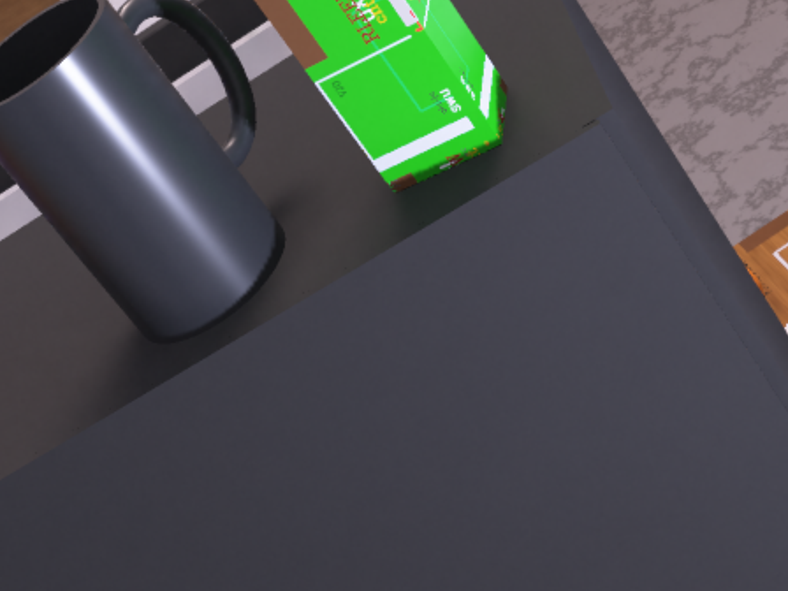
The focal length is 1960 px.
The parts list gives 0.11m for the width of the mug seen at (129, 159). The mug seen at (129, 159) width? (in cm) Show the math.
Actual span: about 11.0 cm (as stated)
There's nothing to calculate: the width is 11.0 cm.
